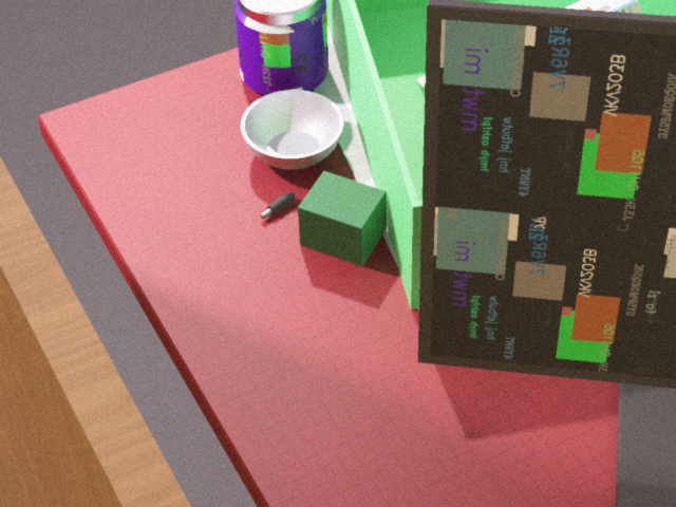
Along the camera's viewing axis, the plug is 4.4 feet out.
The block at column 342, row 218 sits 4.2 feet from the camera.
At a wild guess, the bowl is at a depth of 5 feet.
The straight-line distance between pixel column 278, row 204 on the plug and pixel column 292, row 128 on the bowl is 0.3 feet.
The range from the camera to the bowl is 4.6 feet.
